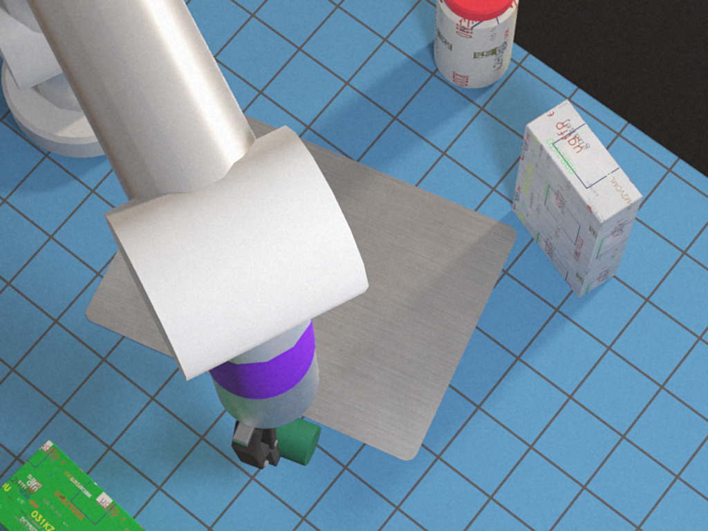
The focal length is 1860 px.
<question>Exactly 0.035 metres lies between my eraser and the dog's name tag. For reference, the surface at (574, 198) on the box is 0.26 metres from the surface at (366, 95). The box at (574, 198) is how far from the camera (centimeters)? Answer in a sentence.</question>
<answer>The depth of the box at (574, 198) is 132 cm.</answer>
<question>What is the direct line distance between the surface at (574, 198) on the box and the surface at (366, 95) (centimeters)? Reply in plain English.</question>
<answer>Straight-line distance, the surface at (574, 198) on the box to the surface at (366, 95): 26 cm.</answer>
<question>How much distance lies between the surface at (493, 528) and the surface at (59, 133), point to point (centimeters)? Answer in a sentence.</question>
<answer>A string stretched from the surface at (493, 528) to the surface at (59, 133) would measure 45.9 cm.</answer>
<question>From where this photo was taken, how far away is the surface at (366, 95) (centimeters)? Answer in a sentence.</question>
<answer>The distance between the lens and the surface at (366, 95) is 151.4 cm.</answer>
